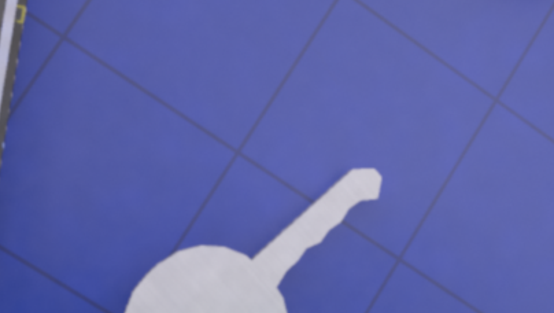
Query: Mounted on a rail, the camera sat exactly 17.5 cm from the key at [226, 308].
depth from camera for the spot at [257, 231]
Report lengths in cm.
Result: 18.1
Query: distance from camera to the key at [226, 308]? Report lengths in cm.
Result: 17.5
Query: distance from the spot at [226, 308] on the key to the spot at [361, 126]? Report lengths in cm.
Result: 4.3
